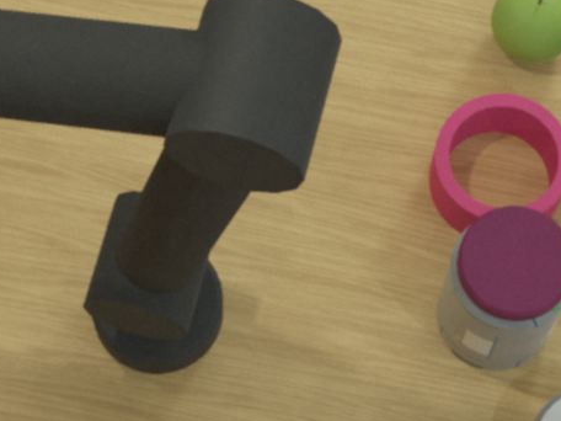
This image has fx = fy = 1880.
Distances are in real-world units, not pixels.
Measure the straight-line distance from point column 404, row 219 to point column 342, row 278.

The vector from point column 404, row 219 to point column 342, row 278 has a length of 6.3 centimeters.

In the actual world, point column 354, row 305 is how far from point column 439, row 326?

The distance from point column 354, row 305 to point column 439, row 326 is 6.2 centimeters.

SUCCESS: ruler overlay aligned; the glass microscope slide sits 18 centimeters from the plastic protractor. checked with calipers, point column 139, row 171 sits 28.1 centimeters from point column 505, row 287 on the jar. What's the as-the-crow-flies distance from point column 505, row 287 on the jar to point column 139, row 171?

Measured in 3D, the distance from point column 505, row 287 on the jar to point column 139, row 171 is 28.1 centimeters.

